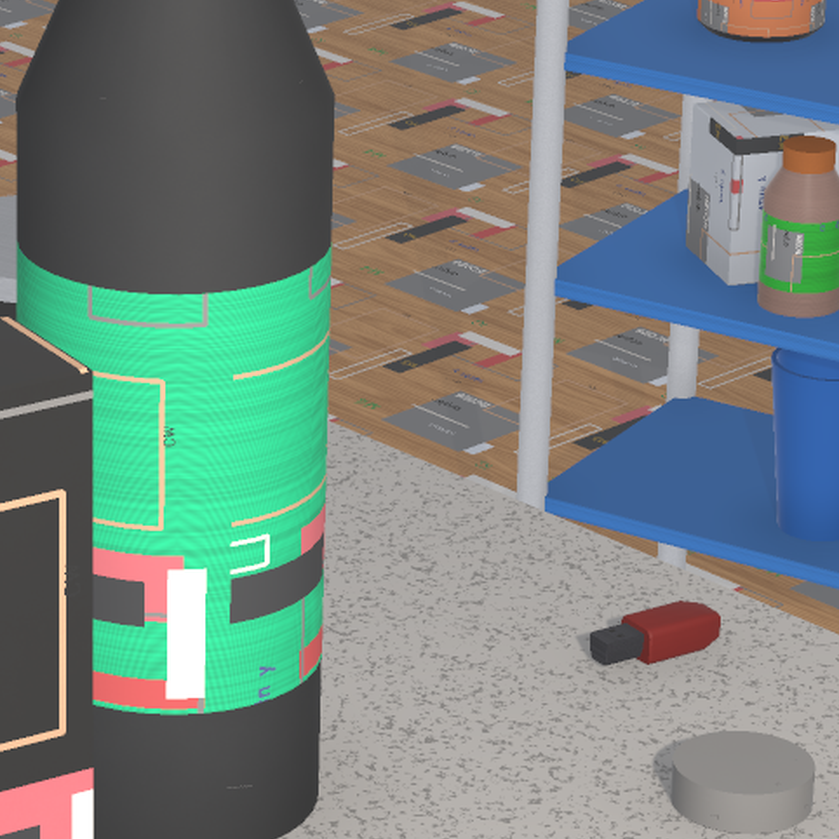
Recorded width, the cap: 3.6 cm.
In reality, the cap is 3.6 cm wide.
